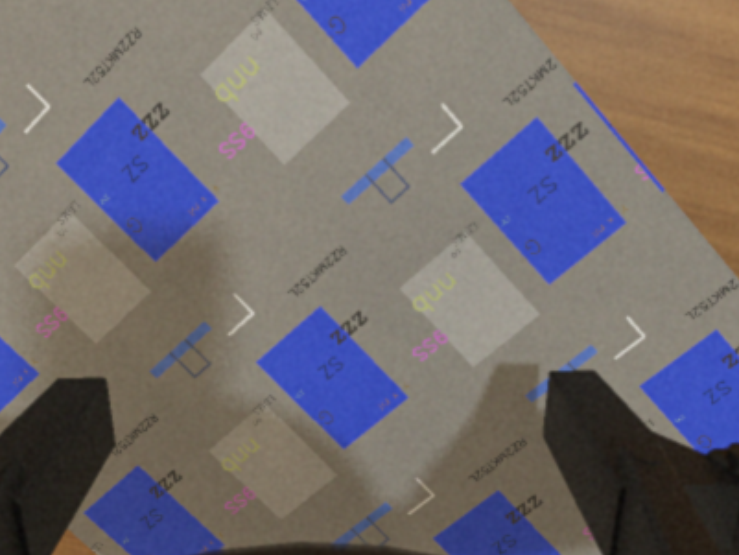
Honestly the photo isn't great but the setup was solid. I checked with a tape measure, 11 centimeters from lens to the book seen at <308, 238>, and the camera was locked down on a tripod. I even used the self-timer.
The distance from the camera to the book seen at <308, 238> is 11 centimeters.
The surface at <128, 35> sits 10 centimeters from the camera.
